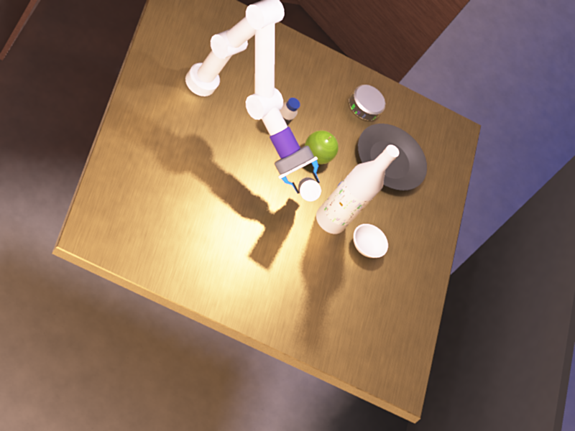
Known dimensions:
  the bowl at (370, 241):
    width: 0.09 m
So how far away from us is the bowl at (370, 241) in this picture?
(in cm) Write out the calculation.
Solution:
Physical span = 9.0 cm (from the question)
Edges: (356, 228), (383, 254)
Span in the image = √((383 - 356)² + (254 - 228)²) = 37 px
Focal length ≈ 1950 px
Distance from the camera = focal length × physical span / span in the image = 1950 × 9.0 / 37 = 474.3 cm
